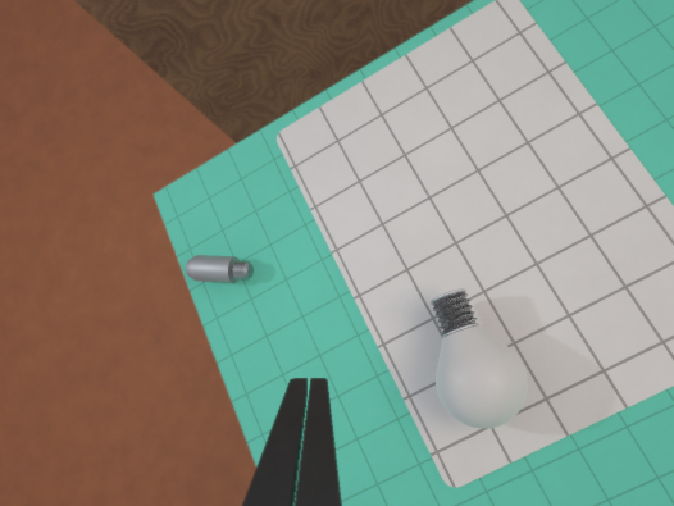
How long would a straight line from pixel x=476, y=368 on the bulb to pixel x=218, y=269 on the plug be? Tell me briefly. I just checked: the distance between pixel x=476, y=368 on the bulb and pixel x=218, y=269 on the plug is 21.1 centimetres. 21.1 centimetres
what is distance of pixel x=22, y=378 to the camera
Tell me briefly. Depth: 154.9 centimetres.
